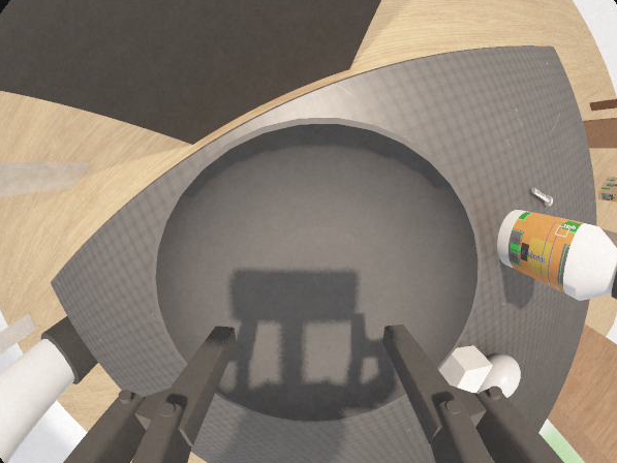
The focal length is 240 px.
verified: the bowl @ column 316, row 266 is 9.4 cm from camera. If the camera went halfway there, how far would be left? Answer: That would be 4.7 cm.
